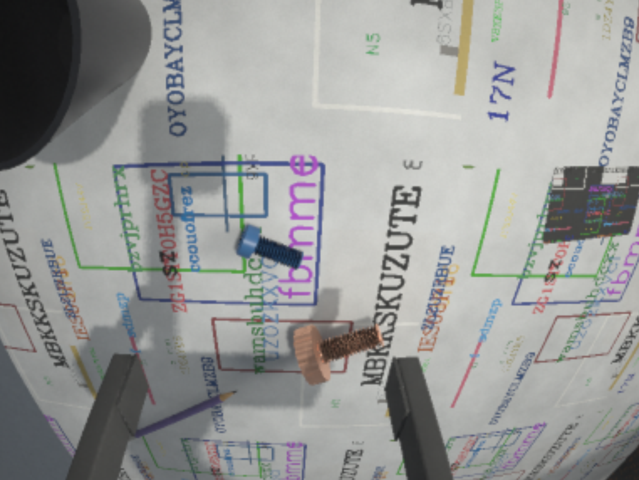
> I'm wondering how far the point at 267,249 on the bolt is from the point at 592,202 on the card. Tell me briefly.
Just about 215 millimeters.
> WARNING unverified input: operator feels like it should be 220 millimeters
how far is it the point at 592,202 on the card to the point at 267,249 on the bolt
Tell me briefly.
Estimated: 215 millimeters.
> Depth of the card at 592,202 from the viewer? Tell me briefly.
Roughly 226 millimeters.
